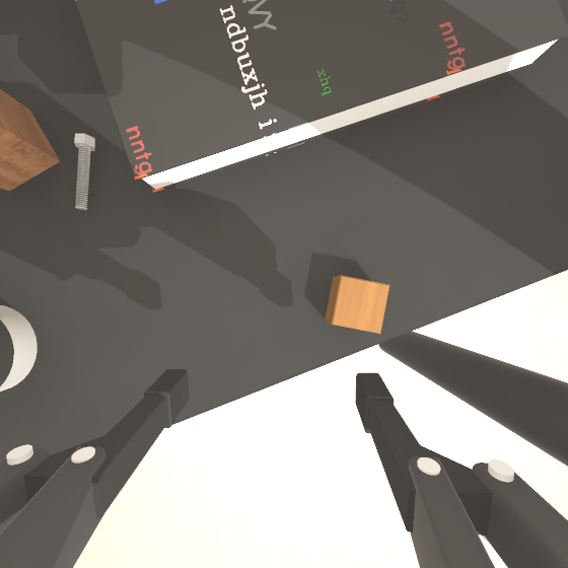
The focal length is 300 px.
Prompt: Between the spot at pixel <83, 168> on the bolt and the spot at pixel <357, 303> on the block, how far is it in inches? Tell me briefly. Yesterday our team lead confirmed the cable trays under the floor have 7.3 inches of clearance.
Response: Roughly 6.6 inches in a straight line.

